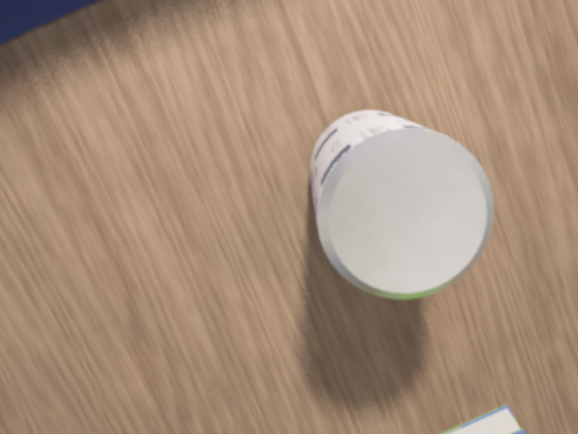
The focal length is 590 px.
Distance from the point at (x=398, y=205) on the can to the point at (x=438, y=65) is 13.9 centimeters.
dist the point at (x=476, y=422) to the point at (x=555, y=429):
5 centimeters.
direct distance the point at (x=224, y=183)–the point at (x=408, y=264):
14.9 centimeters.
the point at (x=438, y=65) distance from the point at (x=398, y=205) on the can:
13.9 centimeters.
